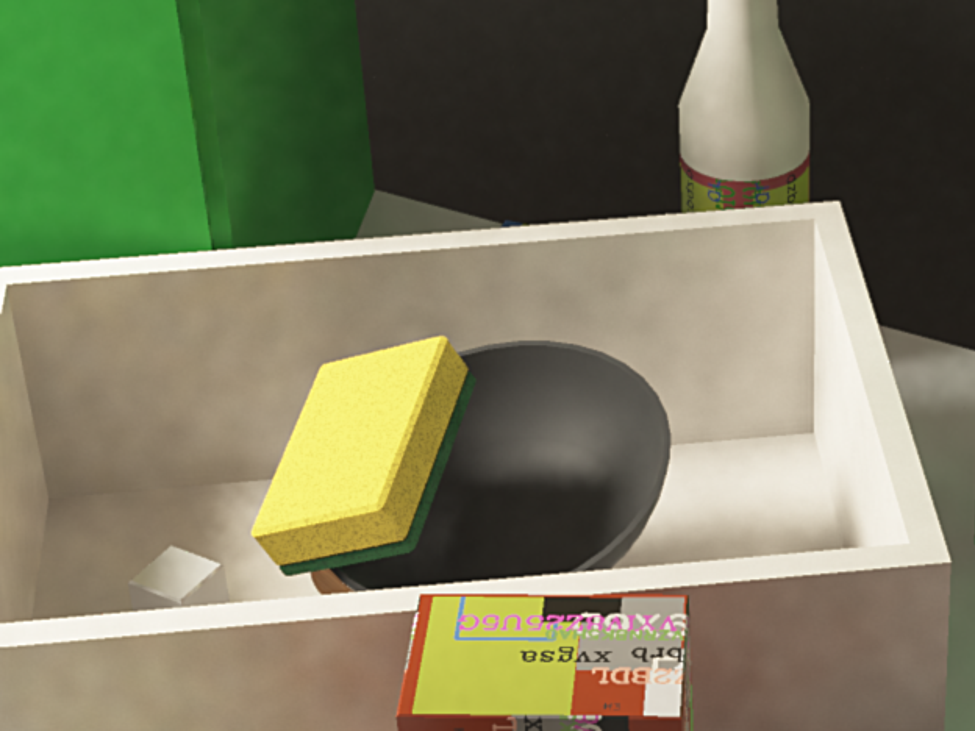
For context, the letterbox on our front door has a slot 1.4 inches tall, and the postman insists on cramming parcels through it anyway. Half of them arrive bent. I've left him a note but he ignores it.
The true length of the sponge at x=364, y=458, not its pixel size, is 4.1 inches.
